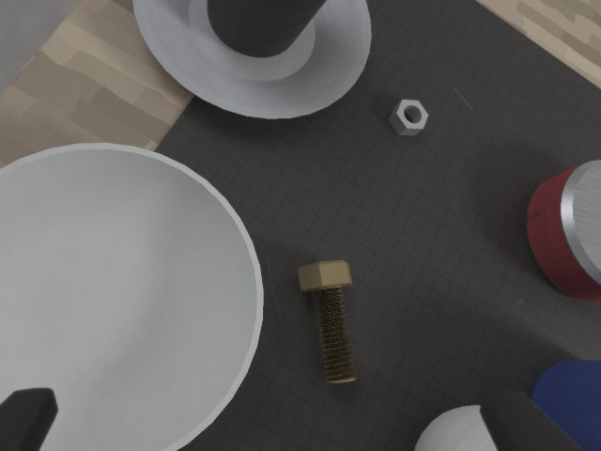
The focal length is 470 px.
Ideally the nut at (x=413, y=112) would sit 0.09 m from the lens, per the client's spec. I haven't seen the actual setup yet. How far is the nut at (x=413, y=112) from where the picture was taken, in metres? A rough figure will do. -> That's 0.3 m.
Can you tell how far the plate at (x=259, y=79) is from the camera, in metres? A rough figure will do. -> Somewhere near 0.28 m.
